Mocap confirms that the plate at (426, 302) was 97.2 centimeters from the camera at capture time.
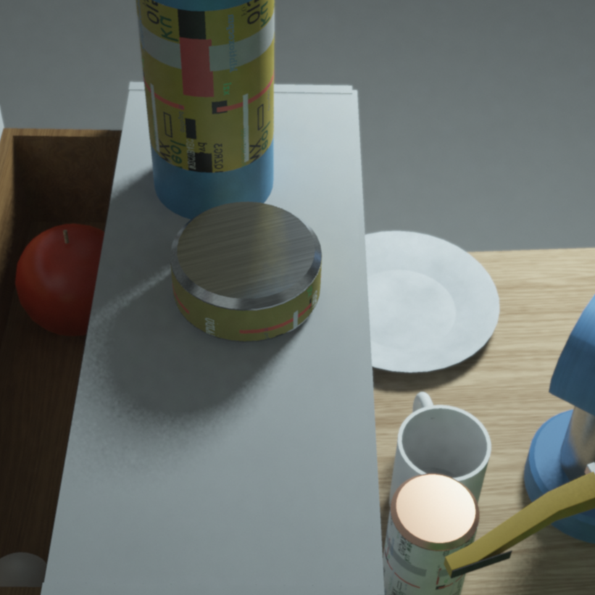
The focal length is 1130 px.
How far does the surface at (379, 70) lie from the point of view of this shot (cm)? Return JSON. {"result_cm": 211.1}
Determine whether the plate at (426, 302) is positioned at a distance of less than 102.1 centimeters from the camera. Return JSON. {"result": true}
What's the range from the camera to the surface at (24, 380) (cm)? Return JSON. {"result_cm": 64.4}
